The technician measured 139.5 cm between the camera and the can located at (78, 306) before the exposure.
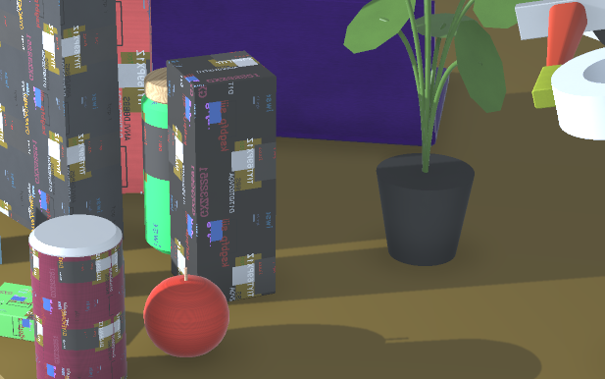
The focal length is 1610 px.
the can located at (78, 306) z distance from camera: 139.5 cm
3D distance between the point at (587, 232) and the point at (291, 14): 41.8 cm
